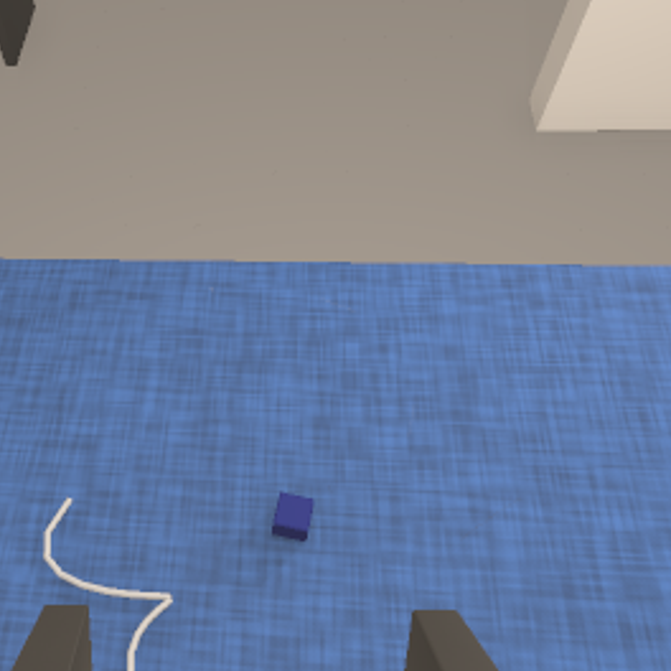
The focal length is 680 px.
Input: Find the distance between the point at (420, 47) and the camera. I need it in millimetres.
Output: 2259 mm
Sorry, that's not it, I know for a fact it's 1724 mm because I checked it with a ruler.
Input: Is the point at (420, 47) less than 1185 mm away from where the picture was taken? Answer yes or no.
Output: No
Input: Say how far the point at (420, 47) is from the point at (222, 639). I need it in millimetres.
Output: 1647 mm
